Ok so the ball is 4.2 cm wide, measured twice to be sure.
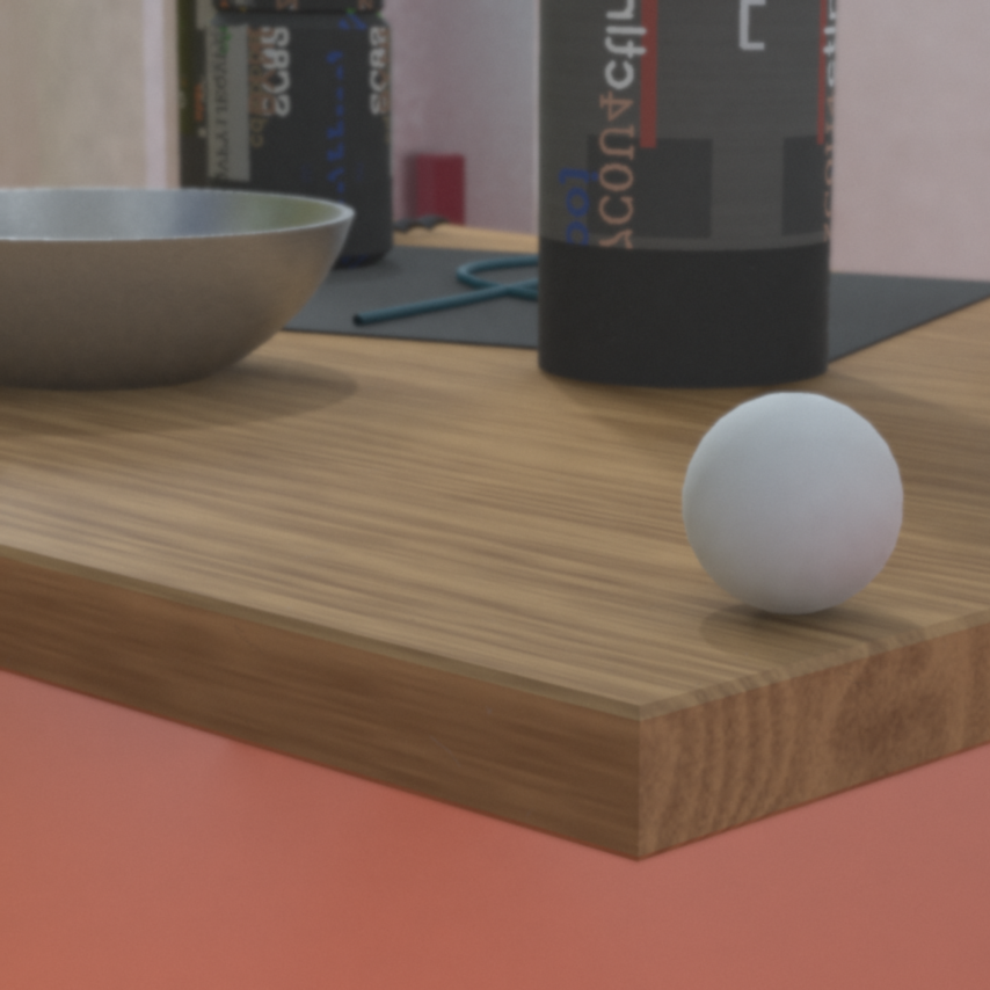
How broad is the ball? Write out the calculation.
Actual size ≈ 4.2 cm (given)
So the width is 4.2 cm.
